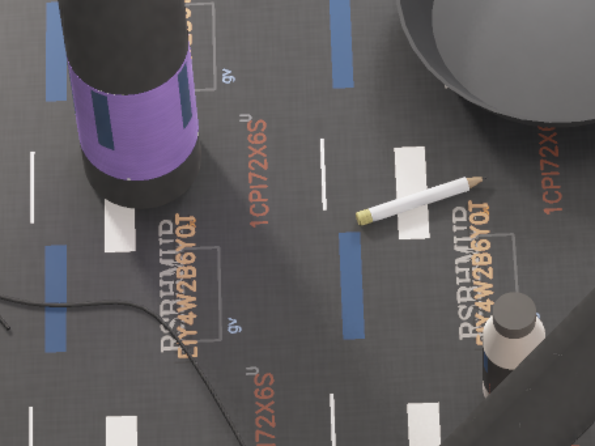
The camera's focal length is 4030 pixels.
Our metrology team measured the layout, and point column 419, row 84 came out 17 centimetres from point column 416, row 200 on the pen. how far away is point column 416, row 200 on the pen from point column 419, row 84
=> 17 centimetres
